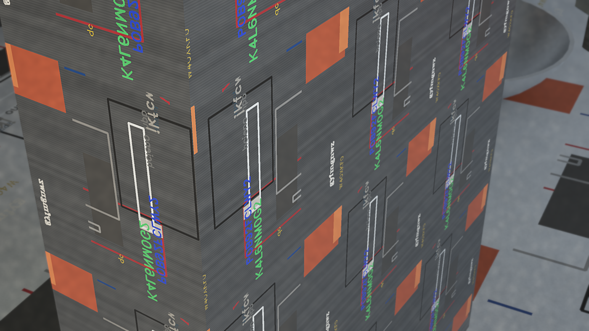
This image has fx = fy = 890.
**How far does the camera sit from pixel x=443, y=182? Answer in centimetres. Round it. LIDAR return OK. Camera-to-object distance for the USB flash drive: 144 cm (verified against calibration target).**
32 cm.

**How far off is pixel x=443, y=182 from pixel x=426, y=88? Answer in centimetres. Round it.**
5 cm.

